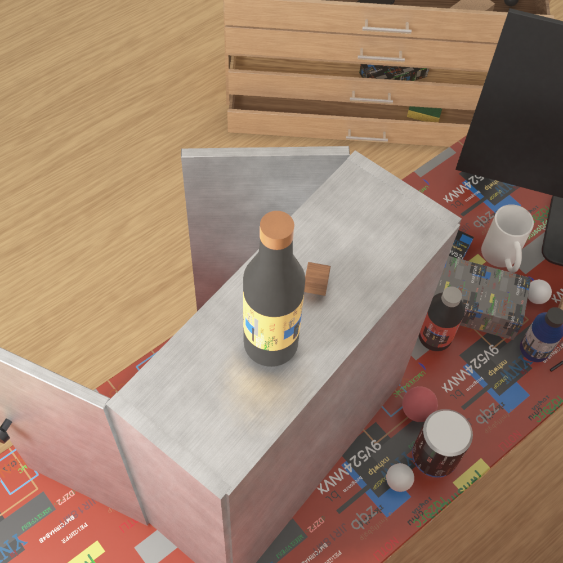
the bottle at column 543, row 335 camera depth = 142.1 cm
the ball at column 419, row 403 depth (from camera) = 138.9 cm
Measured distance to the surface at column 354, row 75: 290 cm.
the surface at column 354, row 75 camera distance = 290 cm
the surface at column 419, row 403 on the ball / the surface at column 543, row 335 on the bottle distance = 25.1 cm
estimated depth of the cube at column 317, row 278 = 106.1 cm
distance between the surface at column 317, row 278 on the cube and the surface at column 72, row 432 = 38.3 cm
